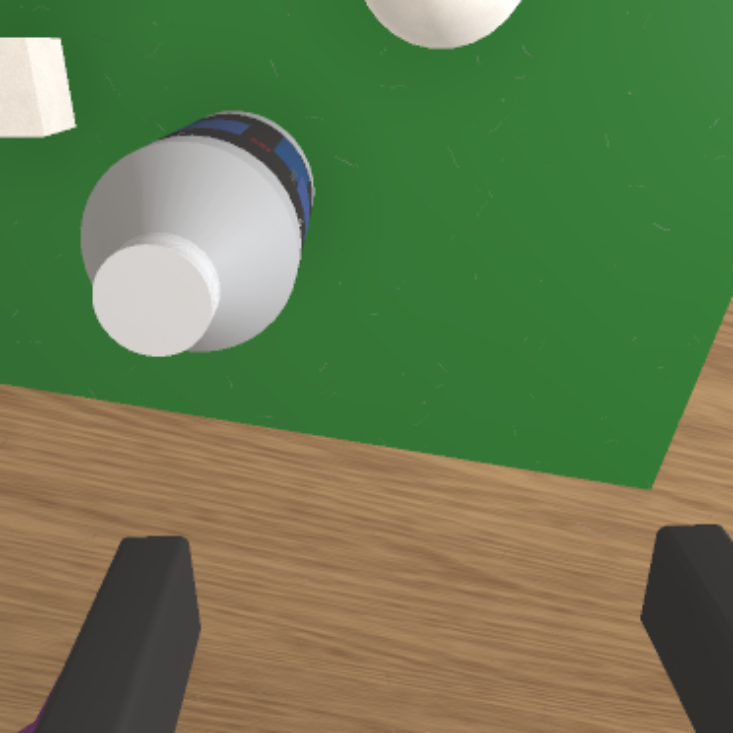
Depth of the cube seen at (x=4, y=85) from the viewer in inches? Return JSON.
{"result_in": 10.9}
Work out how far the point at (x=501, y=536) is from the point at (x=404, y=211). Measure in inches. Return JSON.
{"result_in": 7.6}
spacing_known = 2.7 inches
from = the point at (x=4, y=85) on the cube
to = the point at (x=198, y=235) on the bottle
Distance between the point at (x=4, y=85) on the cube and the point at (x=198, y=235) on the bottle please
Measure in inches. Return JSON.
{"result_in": 2.7}
